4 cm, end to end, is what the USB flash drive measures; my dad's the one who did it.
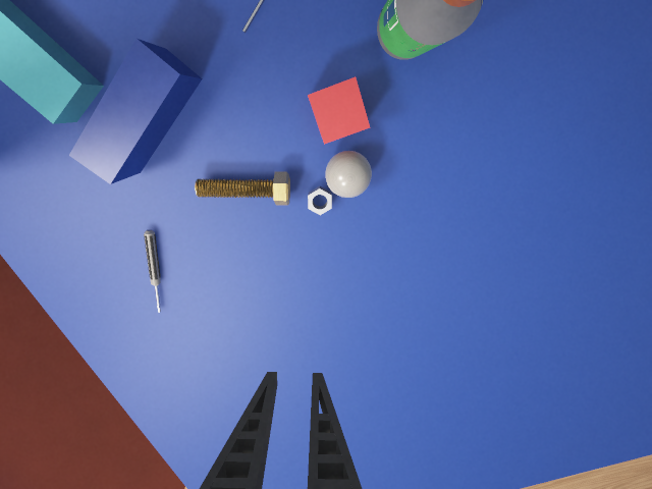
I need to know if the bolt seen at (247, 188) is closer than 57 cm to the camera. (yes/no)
yes
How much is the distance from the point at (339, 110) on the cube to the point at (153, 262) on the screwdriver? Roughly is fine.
27 cm
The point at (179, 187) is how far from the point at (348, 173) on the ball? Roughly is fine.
19 cm
